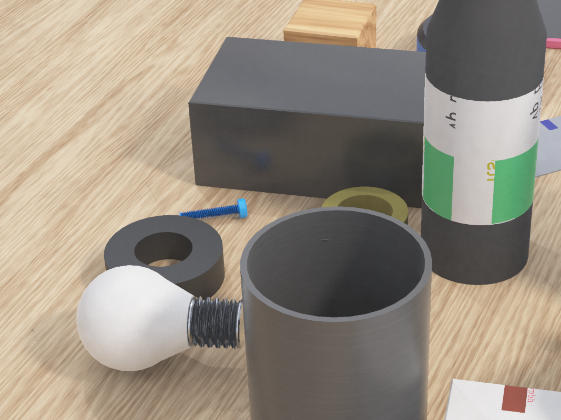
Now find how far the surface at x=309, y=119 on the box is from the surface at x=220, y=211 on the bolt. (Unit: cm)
That's roughly 7.5 centimeters.
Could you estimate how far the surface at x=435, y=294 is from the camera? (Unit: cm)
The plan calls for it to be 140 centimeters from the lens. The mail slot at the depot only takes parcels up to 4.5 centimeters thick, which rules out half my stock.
That's 72 centimeters.
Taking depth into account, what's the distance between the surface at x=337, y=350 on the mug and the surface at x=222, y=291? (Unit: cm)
Somewhere around 18.6 centimeters.
